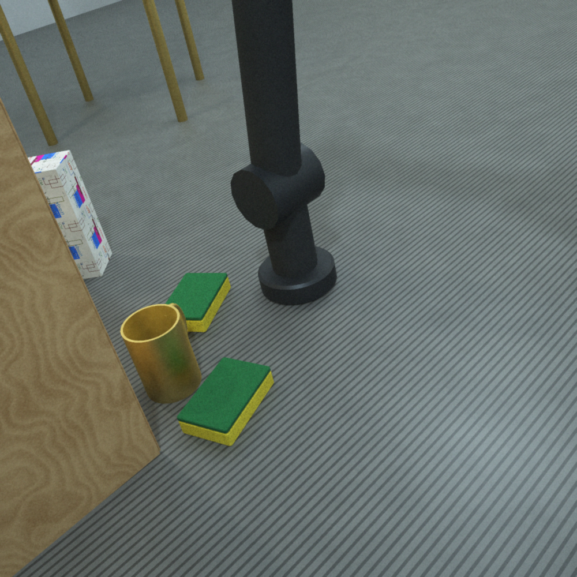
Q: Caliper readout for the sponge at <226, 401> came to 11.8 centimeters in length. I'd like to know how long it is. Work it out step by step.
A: Actual size = 11.8 cm (your figure)
So the length is 11.8 cm.
